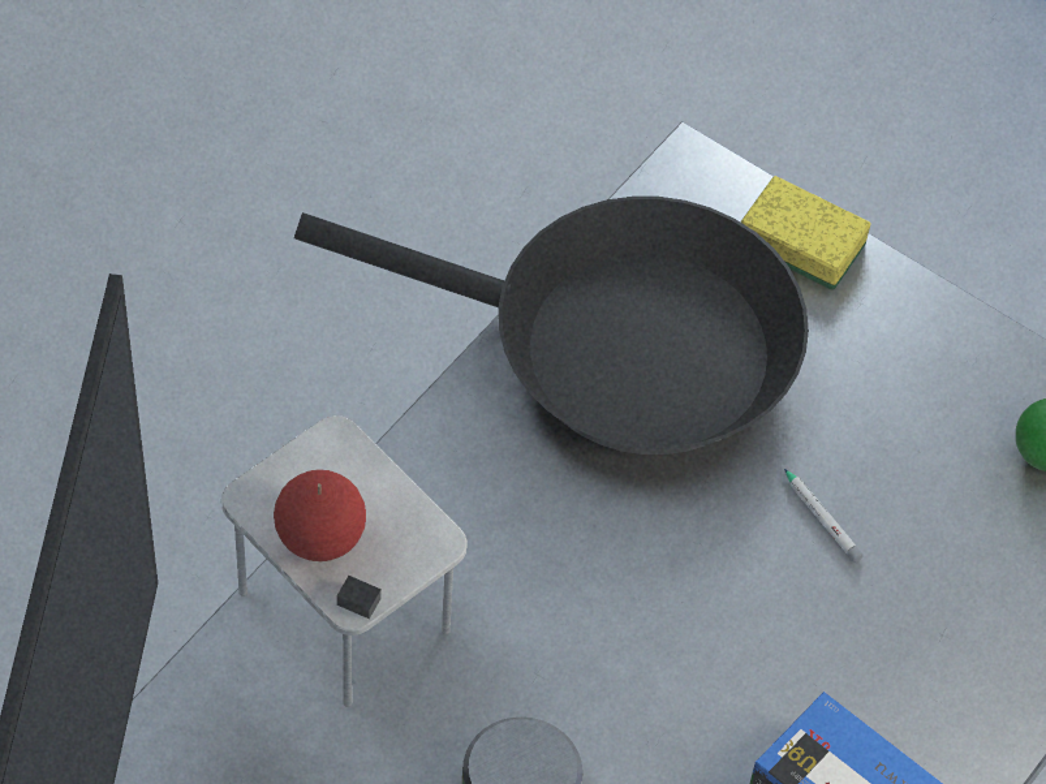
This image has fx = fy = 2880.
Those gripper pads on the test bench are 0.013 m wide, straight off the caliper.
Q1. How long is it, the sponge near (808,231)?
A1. 0.09 m

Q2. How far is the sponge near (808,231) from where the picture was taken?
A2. 2.29 m

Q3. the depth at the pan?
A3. 2.28 m

